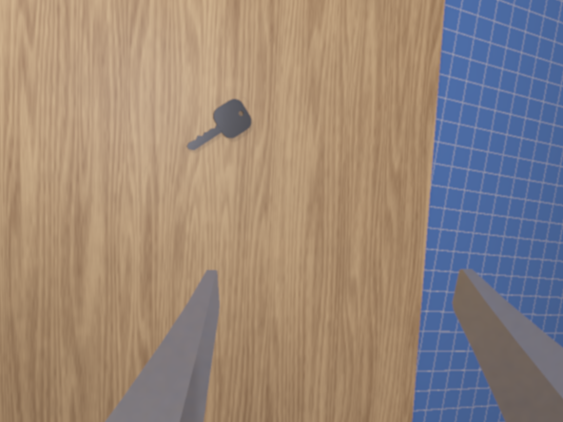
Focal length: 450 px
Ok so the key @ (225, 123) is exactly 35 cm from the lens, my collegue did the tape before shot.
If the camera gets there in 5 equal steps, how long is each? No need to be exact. 7 cm
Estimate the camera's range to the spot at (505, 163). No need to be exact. 46 cm
